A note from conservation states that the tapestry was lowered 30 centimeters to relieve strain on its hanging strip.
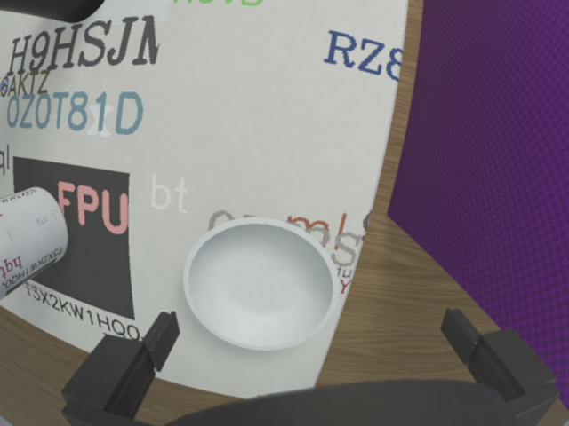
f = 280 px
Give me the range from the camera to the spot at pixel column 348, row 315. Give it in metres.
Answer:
1.044 metres
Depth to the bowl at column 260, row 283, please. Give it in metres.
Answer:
0.149 metres
